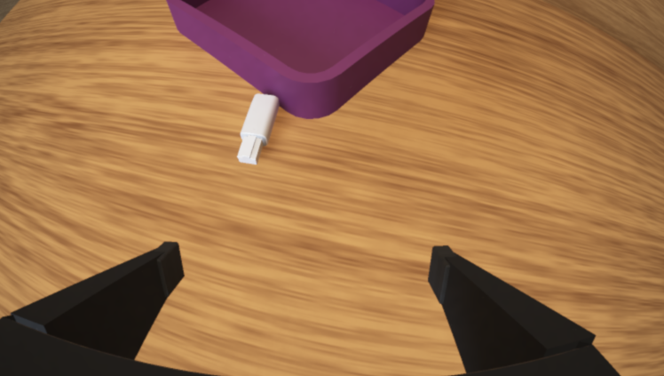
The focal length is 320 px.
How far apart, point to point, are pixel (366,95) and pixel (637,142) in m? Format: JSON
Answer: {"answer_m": 0.295}
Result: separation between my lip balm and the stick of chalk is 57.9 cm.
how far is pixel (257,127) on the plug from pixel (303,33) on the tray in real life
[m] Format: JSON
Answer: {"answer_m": 0.105}
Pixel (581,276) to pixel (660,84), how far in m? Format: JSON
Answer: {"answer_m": 0.392}
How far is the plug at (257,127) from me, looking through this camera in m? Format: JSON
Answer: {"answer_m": 0.193}
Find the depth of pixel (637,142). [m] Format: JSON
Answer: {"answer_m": 0.23}
